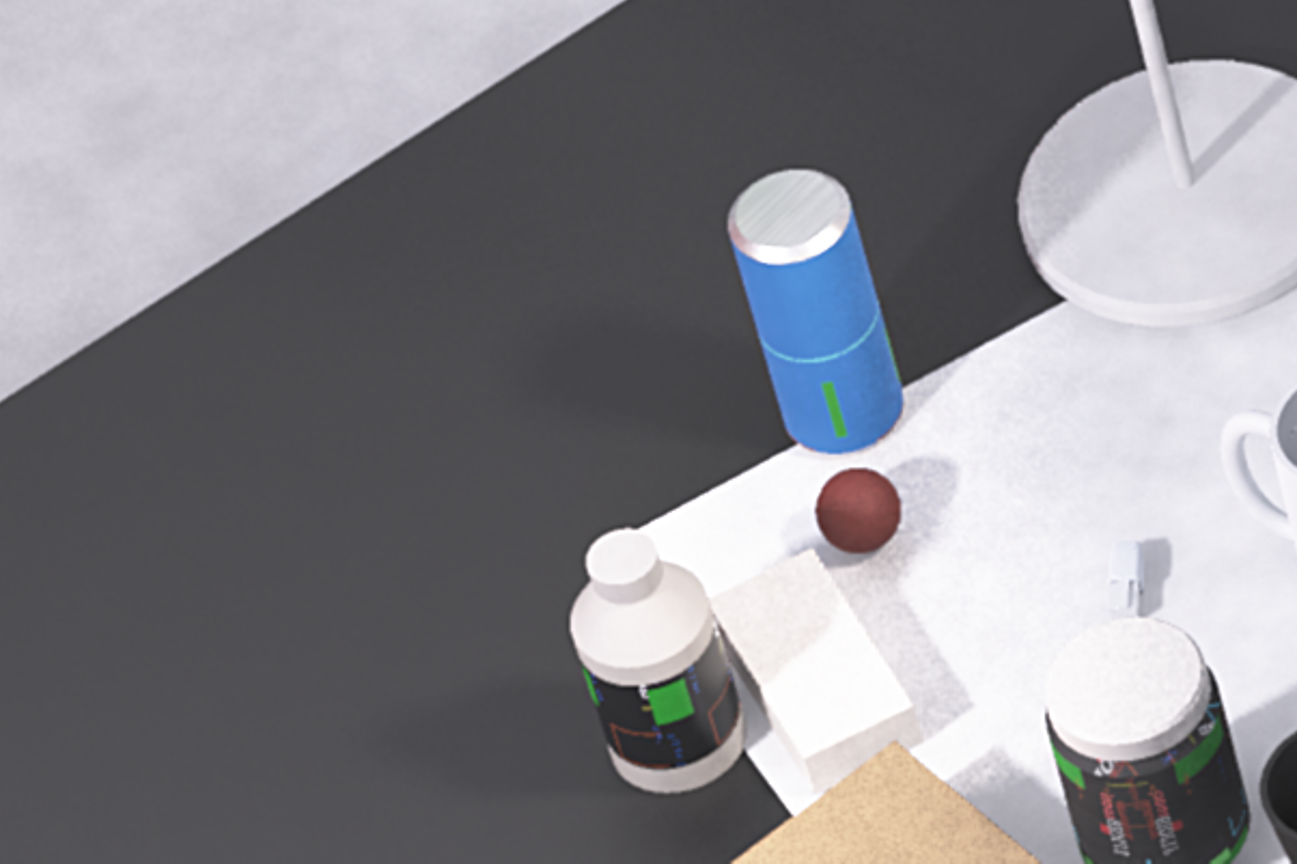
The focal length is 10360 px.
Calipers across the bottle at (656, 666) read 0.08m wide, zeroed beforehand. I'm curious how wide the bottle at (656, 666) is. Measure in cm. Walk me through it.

Physical size = 8.0 cm (as stated)
Answer: 8.0 cm
